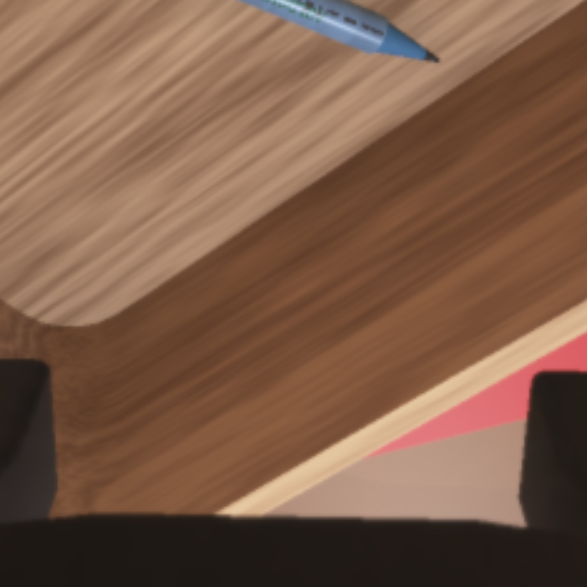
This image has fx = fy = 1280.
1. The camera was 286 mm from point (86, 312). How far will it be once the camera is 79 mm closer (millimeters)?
207 mm
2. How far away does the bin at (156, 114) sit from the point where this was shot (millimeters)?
Approximately 250 mm
